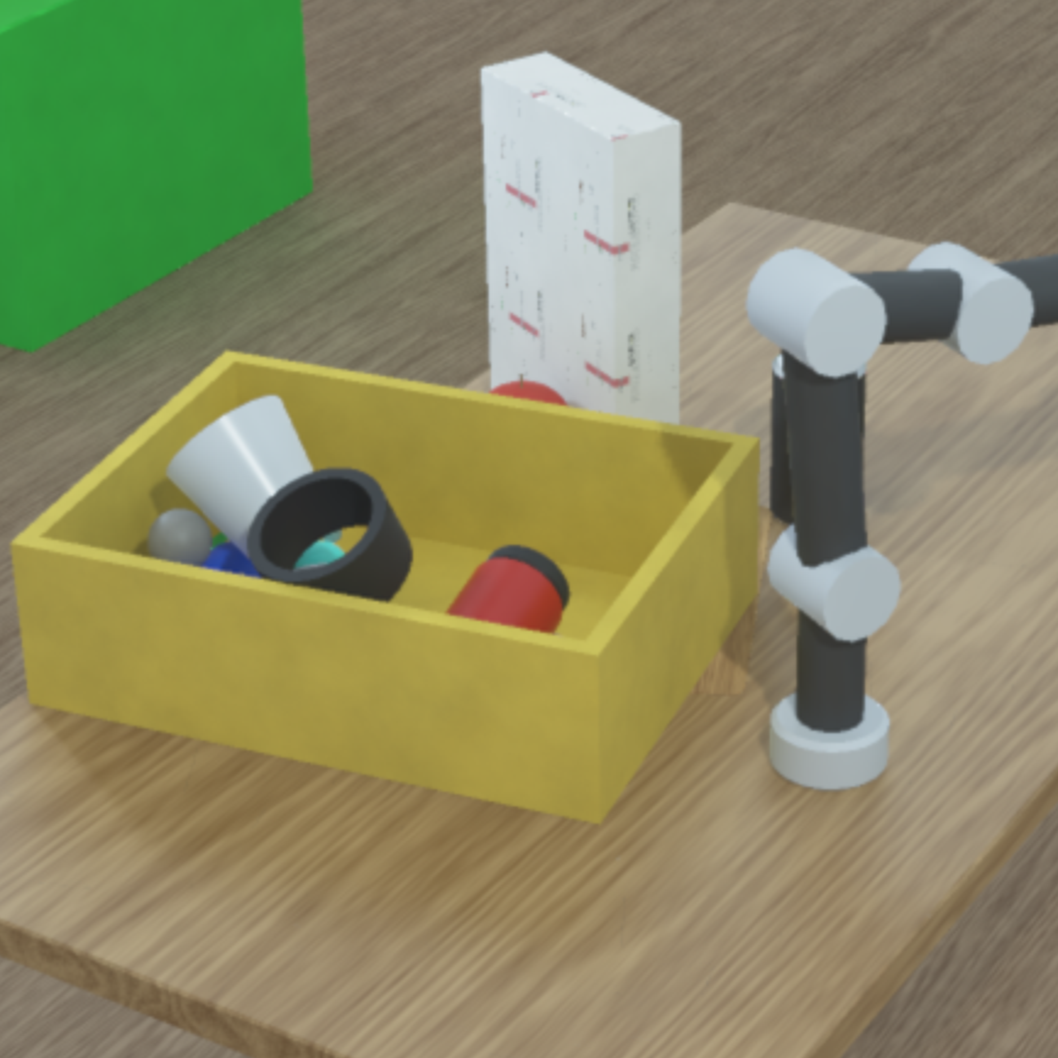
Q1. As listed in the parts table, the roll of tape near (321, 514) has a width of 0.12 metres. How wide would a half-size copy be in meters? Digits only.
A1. 0.06

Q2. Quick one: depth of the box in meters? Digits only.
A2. 2.63

